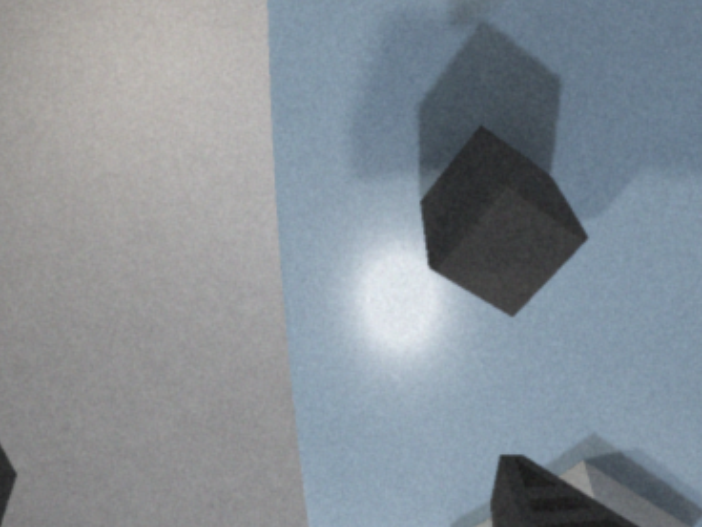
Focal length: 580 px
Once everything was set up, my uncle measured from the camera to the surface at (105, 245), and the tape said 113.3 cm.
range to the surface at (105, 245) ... 113.3 cm
